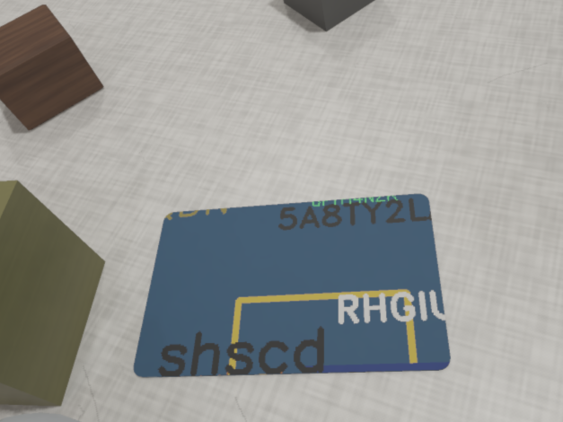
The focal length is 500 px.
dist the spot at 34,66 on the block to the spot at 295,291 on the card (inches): 5.2
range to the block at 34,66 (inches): 7.5
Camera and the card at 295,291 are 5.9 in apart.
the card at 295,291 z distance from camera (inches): 5.9
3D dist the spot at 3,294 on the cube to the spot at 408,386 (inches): 4.1
